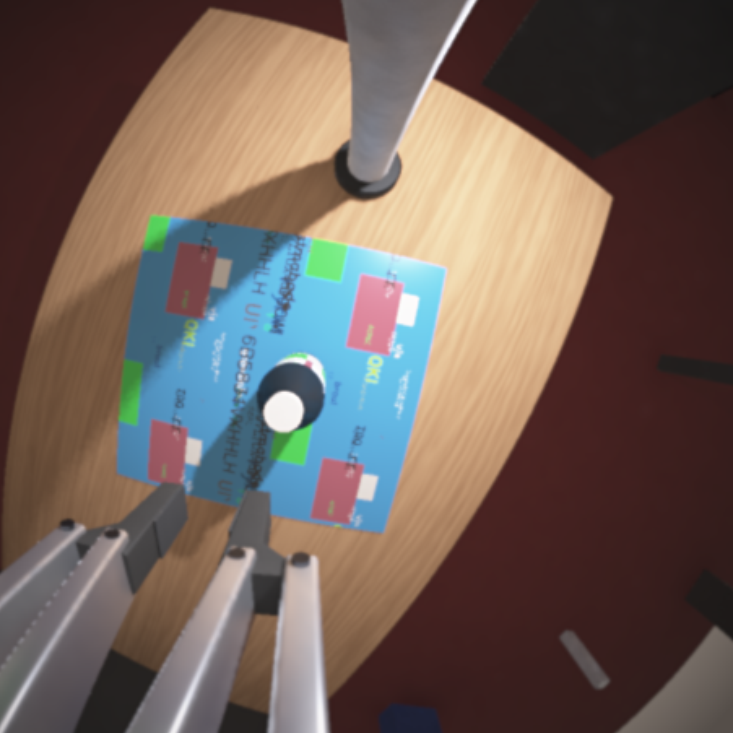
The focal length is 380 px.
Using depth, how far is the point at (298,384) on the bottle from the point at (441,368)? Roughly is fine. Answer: approx. 10 inches
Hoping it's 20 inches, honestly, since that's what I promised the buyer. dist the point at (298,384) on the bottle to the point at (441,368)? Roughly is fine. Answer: approx. 10 inches
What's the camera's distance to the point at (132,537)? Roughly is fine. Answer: approx. 3 inches
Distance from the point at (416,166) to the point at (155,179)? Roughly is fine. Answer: approx. 15 inches
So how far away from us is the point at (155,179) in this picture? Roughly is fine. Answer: approx. 17 inches
